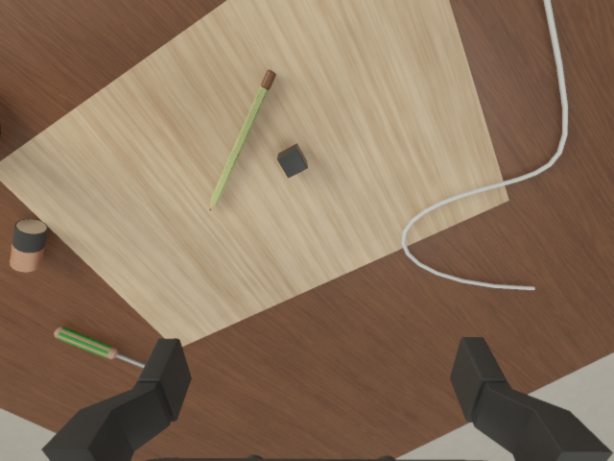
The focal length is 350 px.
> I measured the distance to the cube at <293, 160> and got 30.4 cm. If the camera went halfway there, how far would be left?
15.2 cm
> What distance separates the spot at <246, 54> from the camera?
28.2 cm
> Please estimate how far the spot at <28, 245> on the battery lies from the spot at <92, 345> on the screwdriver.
15.4 cm
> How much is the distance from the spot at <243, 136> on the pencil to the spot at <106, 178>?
14.2 cm
